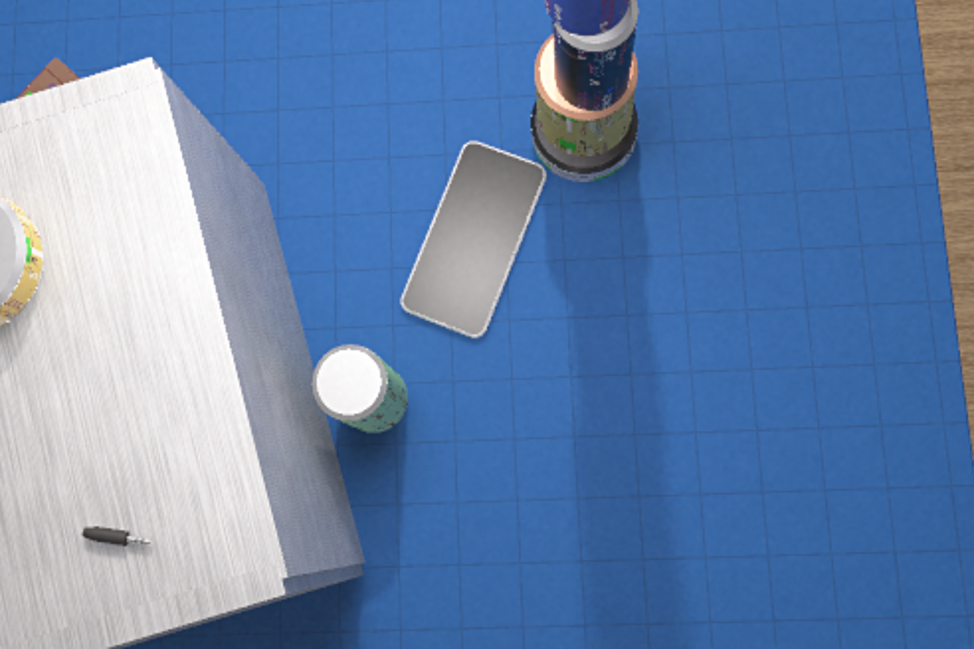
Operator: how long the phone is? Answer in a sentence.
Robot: That's around 5.9 inches.
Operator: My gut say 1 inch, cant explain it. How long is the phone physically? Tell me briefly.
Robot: About 5.9 inches, I think.
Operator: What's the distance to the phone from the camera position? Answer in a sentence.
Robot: The depth is 43.3 inches.
